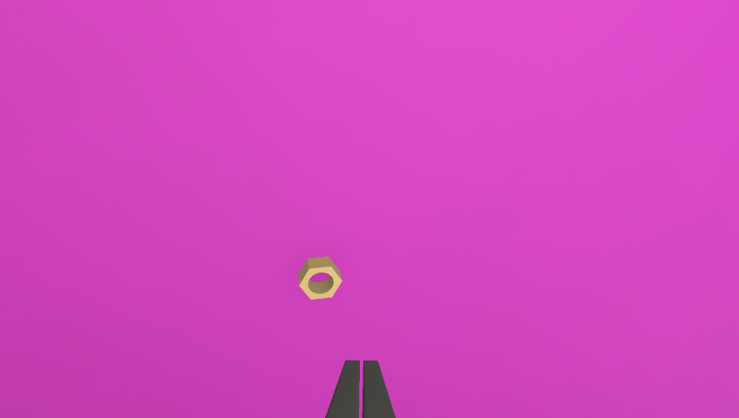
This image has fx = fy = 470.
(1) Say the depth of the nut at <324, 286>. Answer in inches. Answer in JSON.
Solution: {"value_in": 6.5}
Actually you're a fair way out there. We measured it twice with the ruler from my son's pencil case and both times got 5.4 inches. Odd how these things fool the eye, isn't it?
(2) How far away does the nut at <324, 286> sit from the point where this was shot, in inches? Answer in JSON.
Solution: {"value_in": 5.4}
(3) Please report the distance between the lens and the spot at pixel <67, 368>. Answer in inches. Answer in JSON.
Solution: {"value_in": 5.3}
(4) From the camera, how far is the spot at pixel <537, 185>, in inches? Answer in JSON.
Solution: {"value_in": 5.5}
